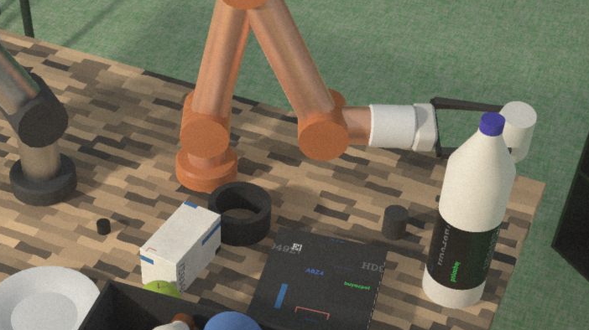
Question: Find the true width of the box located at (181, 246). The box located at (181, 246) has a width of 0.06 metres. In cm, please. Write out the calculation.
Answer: Physical size ≈ 6.0 cm (your figure)
No estimate is needed, so the answer is 6.0 cm.
